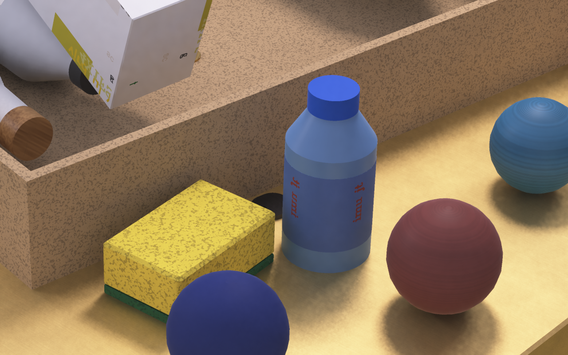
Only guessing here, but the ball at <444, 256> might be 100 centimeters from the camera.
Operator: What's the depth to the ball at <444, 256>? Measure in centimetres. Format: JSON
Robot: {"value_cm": 109}
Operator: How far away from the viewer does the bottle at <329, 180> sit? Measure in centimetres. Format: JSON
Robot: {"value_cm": 113}
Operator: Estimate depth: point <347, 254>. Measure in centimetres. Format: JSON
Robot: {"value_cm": 116}
